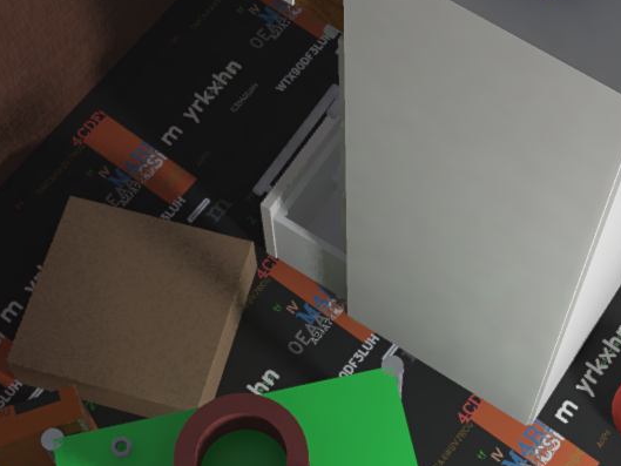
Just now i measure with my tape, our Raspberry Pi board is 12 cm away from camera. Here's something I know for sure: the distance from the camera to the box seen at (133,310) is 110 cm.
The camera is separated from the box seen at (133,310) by 110 cm.
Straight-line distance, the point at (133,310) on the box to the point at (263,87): 24 cm.
